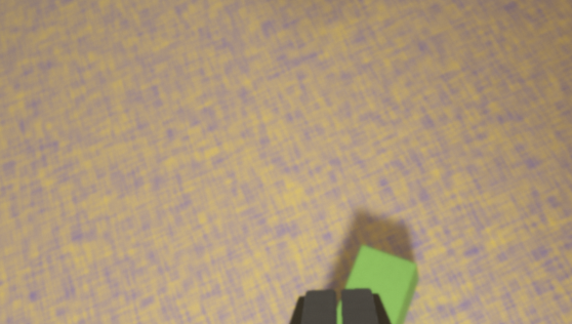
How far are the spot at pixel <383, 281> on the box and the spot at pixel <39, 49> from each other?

0.366 metres

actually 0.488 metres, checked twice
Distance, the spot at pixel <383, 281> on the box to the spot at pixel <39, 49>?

0.488 metres

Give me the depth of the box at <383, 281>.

0.527 metres

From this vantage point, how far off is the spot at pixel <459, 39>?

0.665 metres

